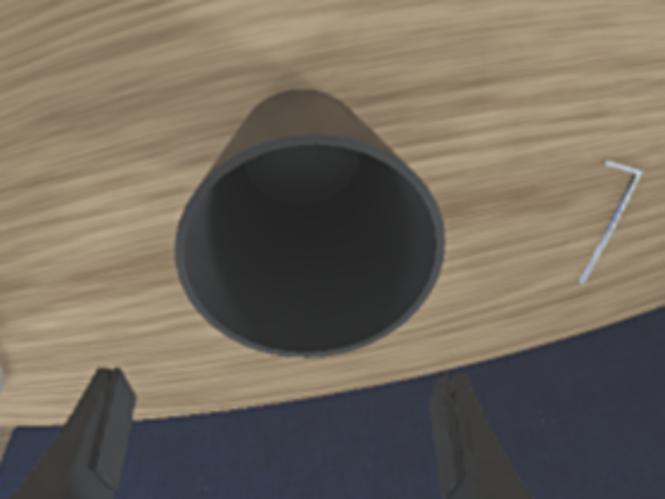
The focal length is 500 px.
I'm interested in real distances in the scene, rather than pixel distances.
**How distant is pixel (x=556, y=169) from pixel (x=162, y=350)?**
25.4 cm

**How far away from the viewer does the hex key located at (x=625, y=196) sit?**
25.9 cm

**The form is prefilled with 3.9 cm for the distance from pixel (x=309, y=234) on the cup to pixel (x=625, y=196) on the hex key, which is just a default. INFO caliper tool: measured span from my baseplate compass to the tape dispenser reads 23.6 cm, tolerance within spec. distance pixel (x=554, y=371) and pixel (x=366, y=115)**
61.3 cm

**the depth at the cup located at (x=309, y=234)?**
22.7 cm

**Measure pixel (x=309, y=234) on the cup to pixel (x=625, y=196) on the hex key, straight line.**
18.7 cm

